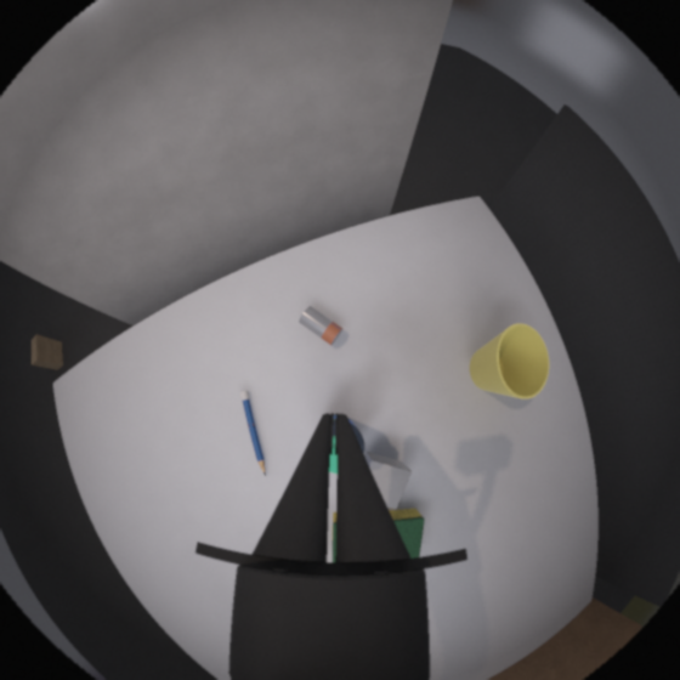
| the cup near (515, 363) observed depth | 0.304 meters |
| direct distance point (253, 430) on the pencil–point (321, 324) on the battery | 0.156 meters |
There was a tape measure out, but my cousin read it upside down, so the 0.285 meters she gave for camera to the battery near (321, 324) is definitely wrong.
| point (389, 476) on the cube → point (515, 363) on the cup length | 0.229 meters |
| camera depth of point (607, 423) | 0.324 meters |
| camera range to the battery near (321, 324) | 0.31 meters |
